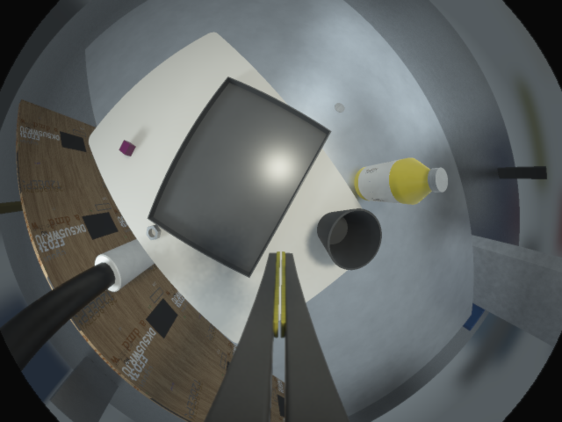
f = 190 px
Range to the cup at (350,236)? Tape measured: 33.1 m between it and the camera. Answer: 33.1 m can't be right. It looks like about 33.1 cm.
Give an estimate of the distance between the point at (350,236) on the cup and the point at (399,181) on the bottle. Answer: 14.7 cm
